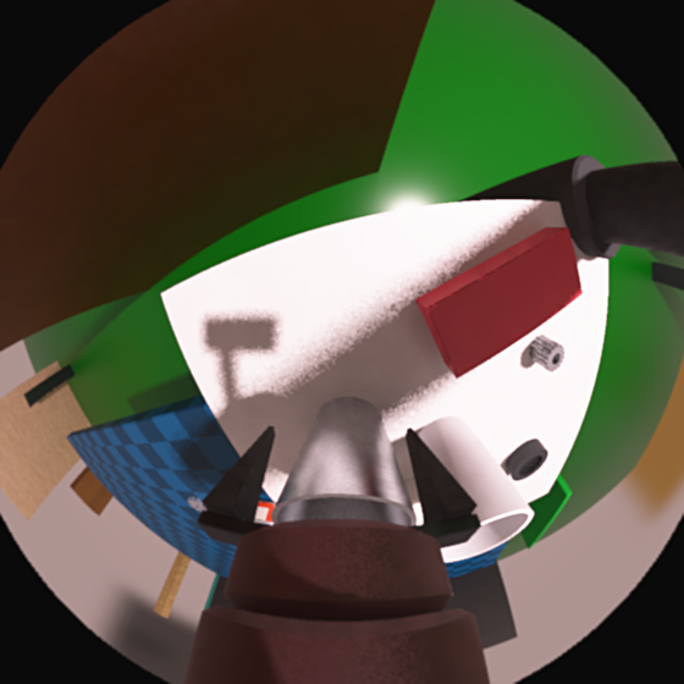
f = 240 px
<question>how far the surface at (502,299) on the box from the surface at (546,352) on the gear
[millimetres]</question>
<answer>68 millimeters.</answer>
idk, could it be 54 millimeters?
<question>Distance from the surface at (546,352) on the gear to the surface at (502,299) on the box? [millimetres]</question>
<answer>68 millimeters.</answer>
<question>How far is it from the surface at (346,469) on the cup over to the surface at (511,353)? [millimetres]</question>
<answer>148 millimeters.</answer>
